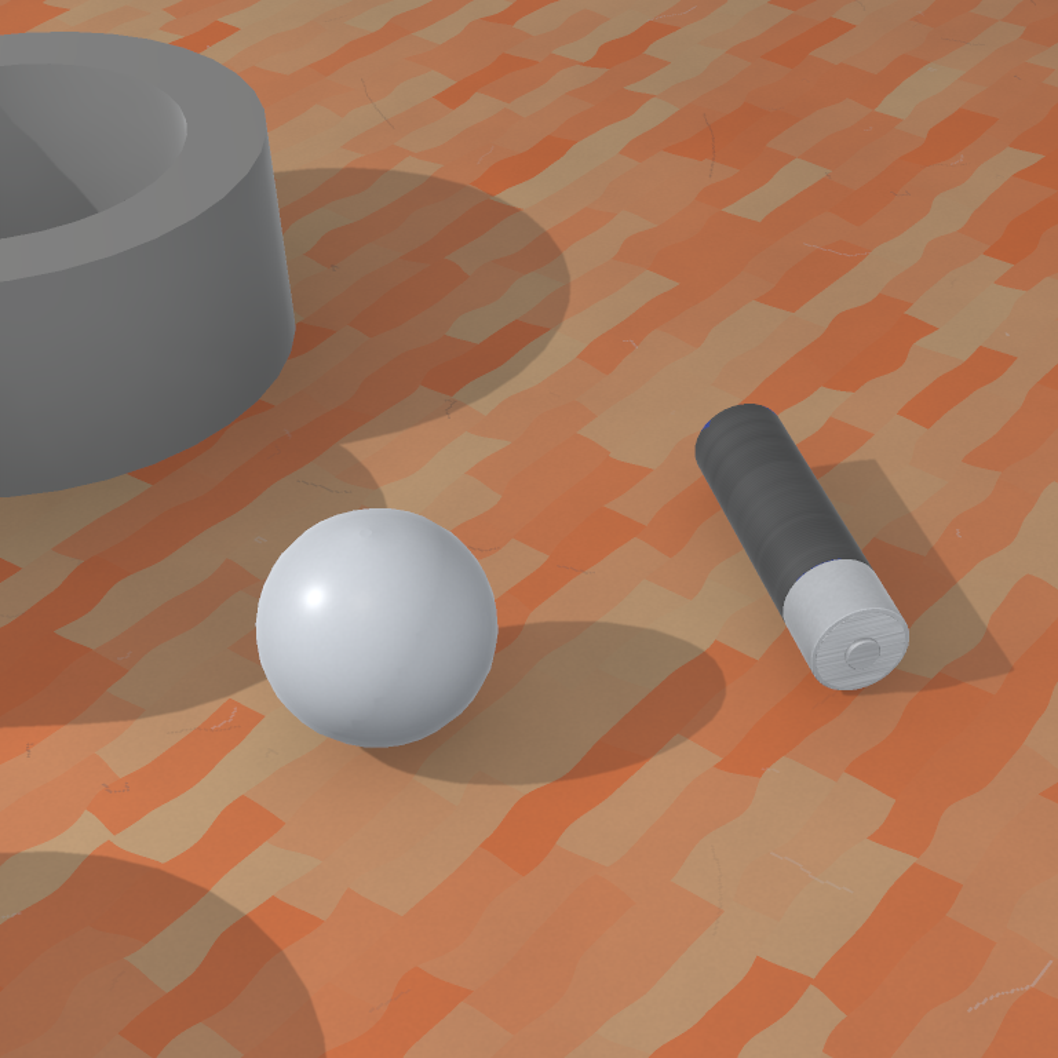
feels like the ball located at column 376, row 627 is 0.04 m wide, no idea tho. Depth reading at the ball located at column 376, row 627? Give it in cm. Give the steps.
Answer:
Physical size ≈ 3.9 cm
Edges: (292, 712), (461, 543)
Size in pixels = sqrt((461 - 292)^2 + (712 - 543)^2) = 239 px
Focal length ≈ 2140 px
Distance from the camera = focal length * physical size / size in pixels = 2140 * 3.9 / 239 = 34.9 cm
